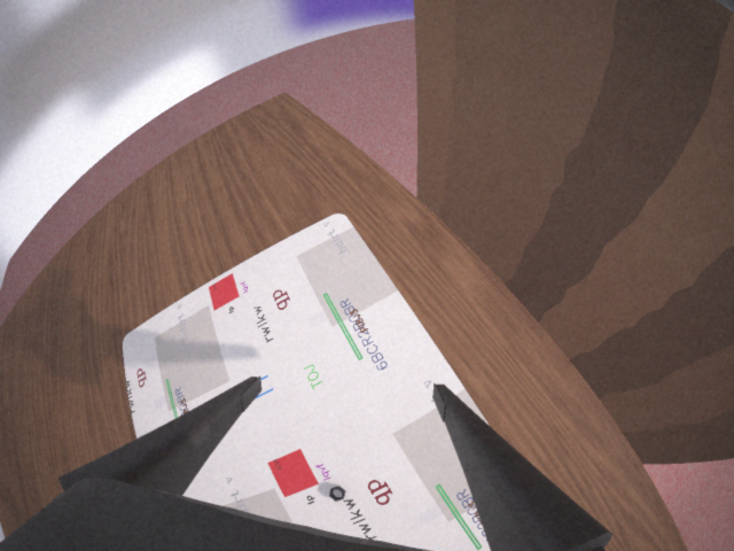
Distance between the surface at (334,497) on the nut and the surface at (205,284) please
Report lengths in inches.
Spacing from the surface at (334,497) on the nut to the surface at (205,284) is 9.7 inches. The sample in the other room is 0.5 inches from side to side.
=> 9.7 inches
